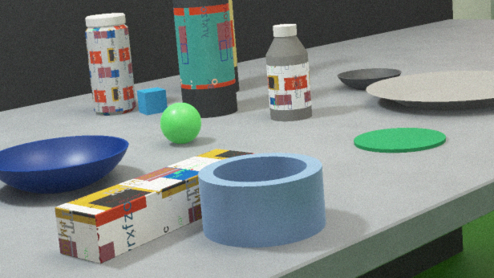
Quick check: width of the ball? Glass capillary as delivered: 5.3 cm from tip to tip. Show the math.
Distance from the camera ≈ 99.4 cm
Endpoints: (160, 123), (200, 123)
Apparent size = 200 - 160 = 40 px
Focal length ≈ 850 px
Real size = distance from the camera · apparent size / focal length = 99.4 · 40 / 850 = 4.7 cm
